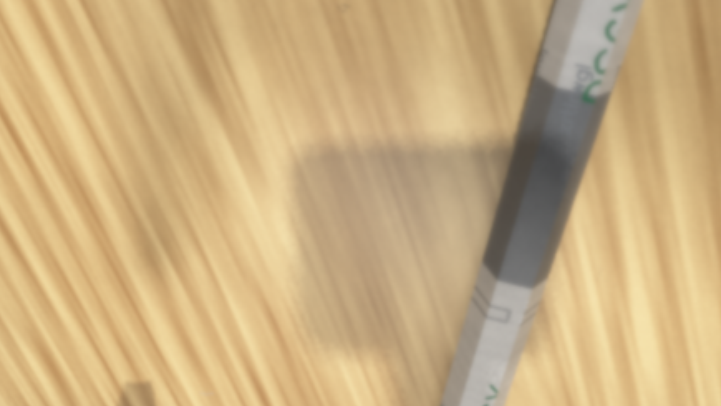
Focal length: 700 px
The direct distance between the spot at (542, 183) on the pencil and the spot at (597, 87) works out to 1.4 cm.
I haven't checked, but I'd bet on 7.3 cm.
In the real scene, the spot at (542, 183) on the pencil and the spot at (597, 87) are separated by 1.4 cm, point to point.
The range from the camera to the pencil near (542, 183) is 9 cm.
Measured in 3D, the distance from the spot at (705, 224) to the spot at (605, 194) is 1.4 cm.
